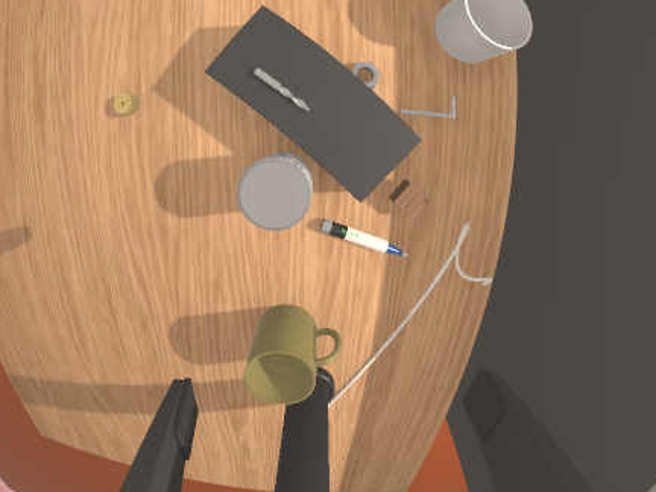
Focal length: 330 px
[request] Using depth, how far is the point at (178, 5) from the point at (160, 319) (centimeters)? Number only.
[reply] 48.3
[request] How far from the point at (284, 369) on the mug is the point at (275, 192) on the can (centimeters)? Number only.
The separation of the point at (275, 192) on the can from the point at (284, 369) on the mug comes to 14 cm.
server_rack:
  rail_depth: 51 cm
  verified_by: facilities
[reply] 14
